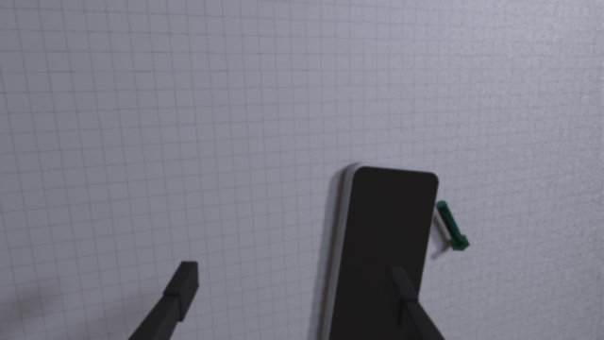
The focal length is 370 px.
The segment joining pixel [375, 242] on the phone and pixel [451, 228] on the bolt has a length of 6.3 cm.
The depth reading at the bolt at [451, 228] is 27 cm.
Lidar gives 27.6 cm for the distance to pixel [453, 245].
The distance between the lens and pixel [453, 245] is 27.6 cm.
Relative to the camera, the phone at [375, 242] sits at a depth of 25 cm.
